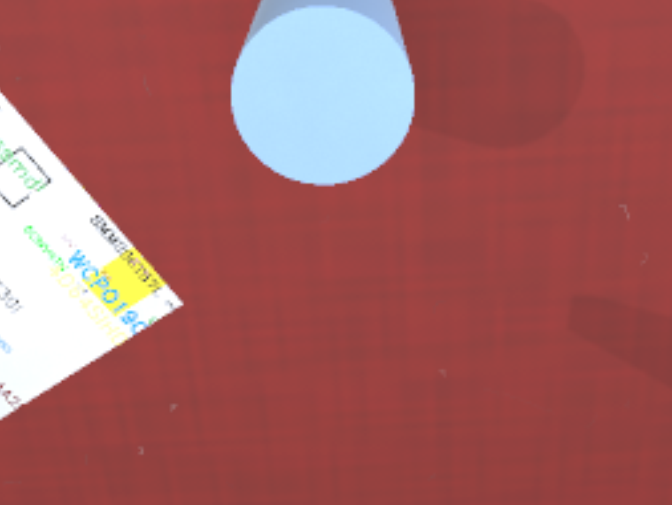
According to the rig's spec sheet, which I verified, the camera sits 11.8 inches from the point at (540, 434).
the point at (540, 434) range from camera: 11.8 inches.
